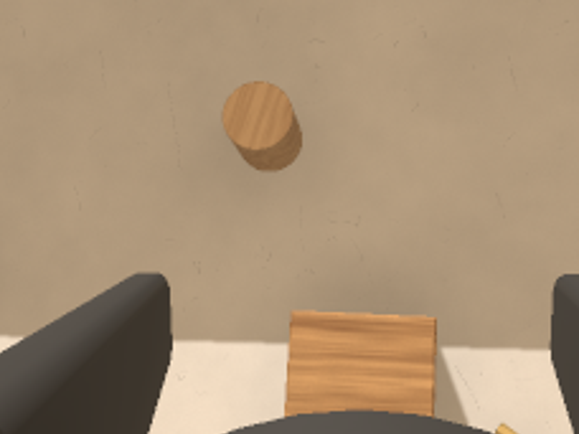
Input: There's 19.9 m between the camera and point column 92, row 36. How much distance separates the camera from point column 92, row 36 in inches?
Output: That 19.9 m doesn't fit this picture. I'd estimate 19.9 inches.
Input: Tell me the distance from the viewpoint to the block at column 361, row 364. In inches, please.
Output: 15.8 inches
